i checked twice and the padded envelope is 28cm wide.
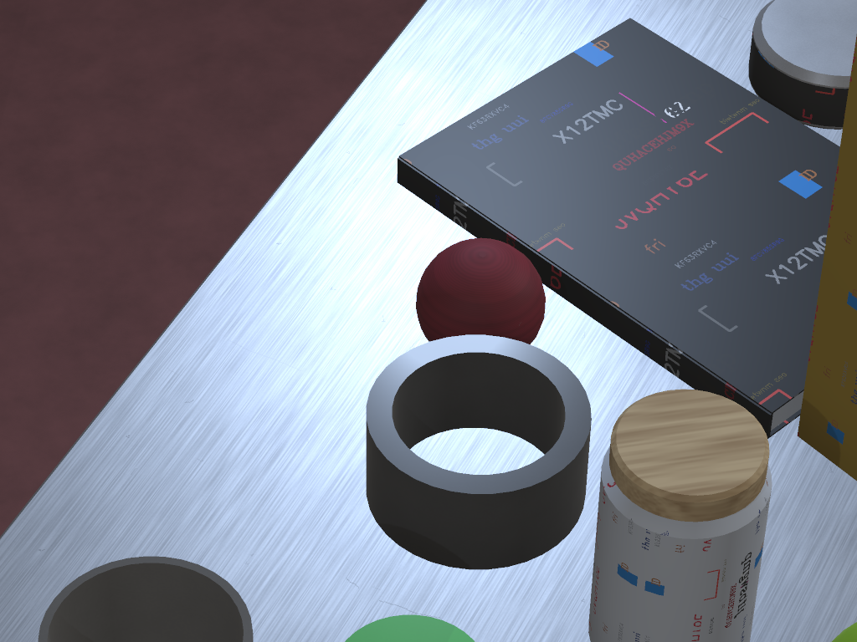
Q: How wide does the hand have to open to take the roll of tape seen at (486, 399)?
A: 9.6cm
